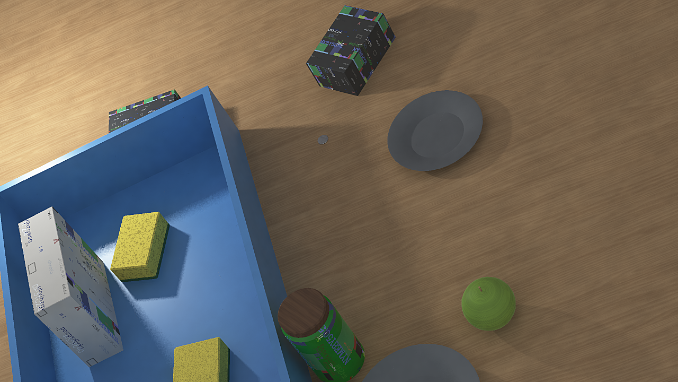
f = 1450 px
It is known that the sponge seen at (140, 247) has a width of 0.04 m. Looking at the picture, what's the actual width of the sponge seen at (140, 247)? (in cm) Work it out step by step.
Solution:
Physical size ≈ 4.0 cm (given)
So the width is 4.0 cm.
